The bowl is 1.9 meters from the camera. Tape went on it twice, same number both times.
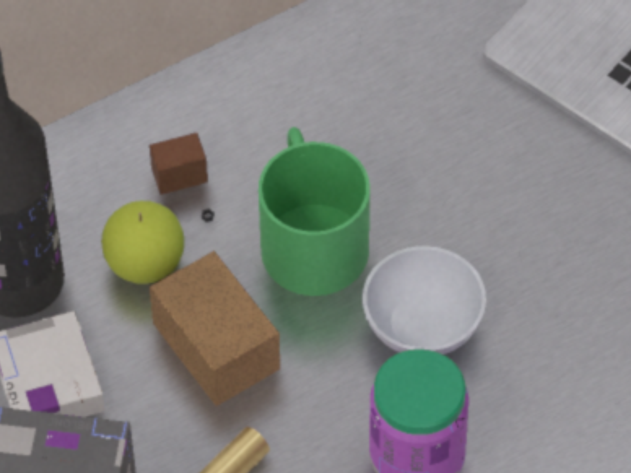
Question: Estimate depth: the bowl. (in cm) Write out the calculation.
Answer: Distance from the camera: about 190.0 cm (as stated)
No estimate is needed, so the answer is 190.0 cm.
